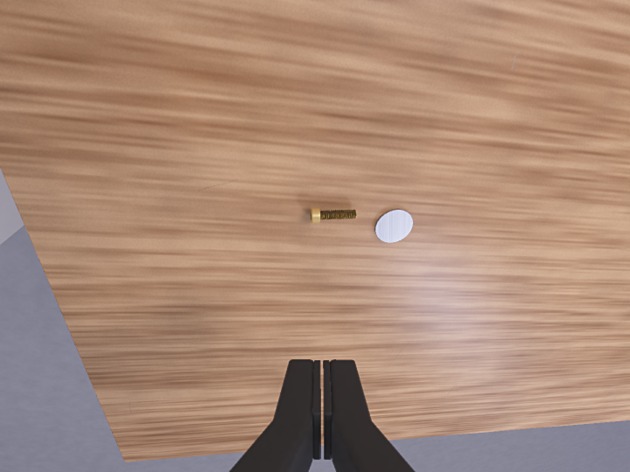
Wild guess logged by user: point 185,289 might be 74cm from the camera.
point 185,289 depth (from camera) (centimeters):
20.7
